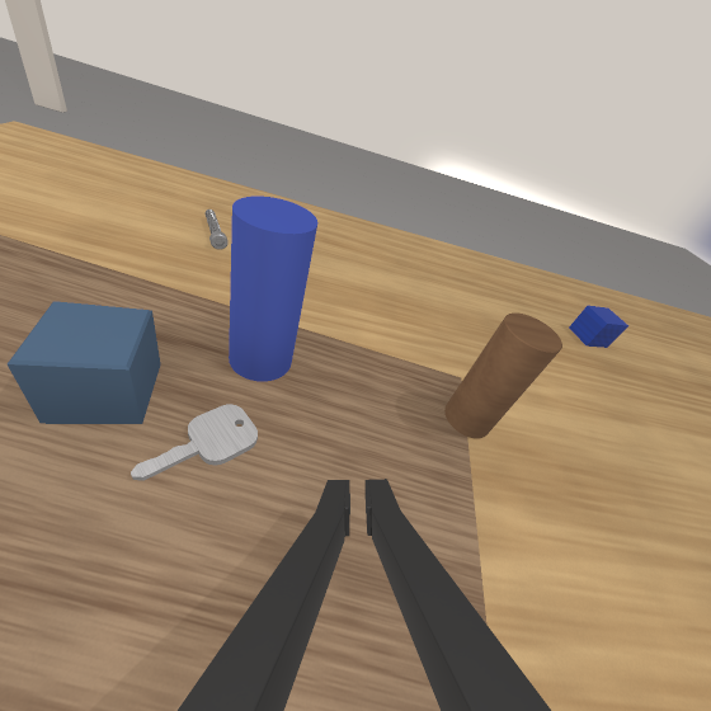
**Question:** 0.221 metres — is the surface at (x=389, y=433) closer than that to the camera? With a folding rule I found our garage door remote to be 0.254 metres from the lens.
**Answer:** yes

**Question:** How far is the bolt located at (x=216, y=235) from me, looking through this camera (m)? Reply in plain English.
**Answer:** The camera sees the bolt located at (x=216, y=235) at a depth of 0.259 metres.

